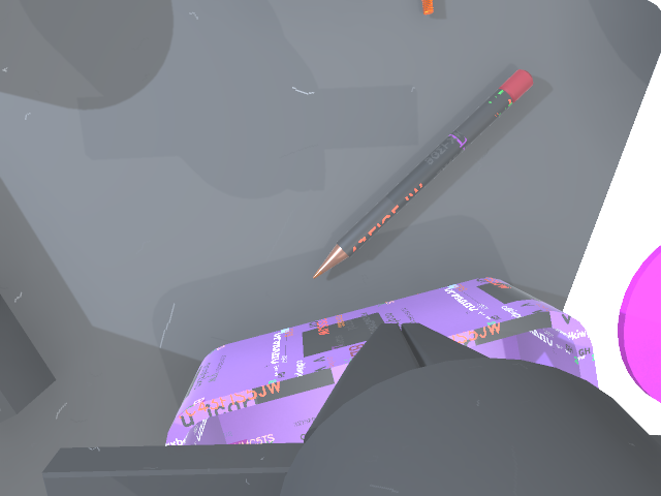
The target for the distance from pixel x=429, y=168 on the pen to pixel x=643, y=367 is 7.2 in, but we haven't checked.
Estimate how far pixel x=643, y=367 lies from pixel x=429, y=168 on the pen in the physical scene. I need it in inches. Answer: 5.4
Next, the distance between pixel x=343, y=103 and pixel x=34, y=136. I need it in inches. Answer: 4.7
